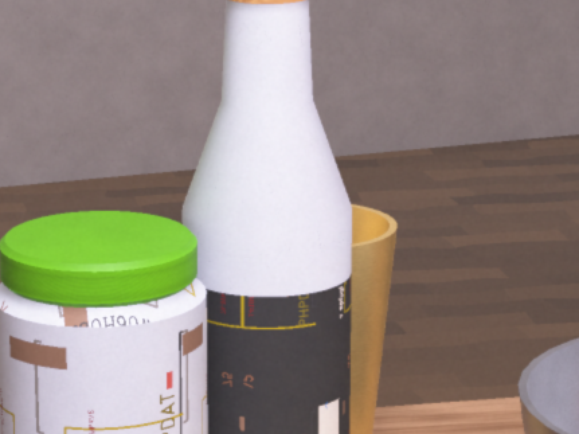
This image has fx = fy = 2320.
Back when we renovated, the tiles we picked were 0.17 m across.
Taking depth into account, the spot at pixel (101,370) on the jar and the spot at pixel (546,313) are 2.547 m apart.
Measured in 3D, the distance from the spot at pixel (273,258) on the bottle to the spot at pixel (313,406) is 0.058 m.
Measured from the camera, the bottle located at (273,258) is 0.794 m away.
